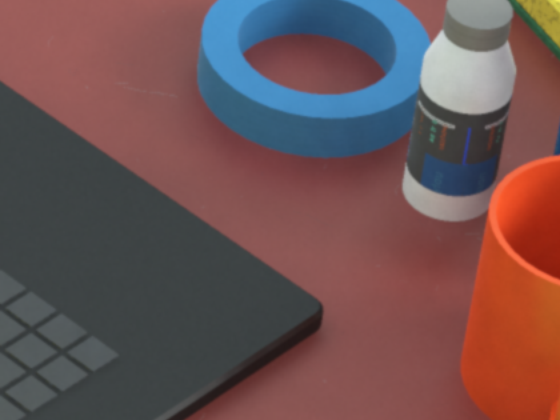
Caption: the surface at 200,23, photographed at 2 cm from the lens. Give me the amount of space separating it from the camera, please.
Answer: I think there's been a mix-up: it looks like 2 m, not 2 cm.
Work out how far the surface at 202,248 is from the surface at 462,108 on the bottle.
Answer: 0.13 m
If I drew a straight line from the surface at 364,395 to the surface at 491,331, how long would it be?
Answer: 0.07 m
